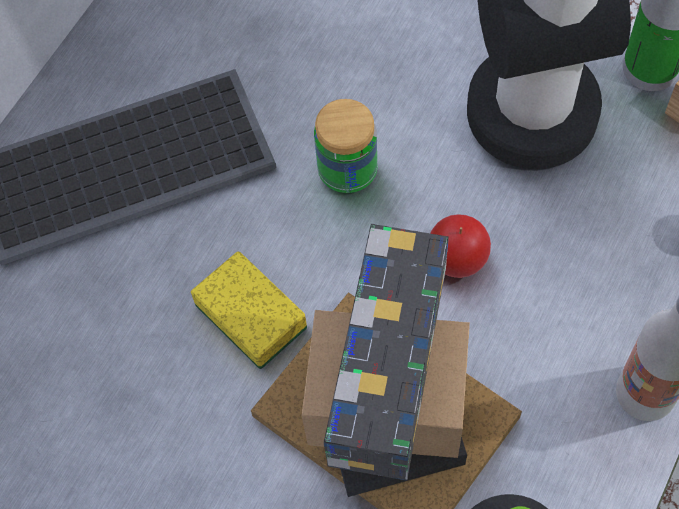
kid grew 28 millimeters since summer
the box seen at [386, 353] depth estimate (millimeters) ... 1004
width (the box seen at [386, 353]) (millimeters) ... 70
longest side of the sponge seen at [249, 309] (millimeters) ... 105
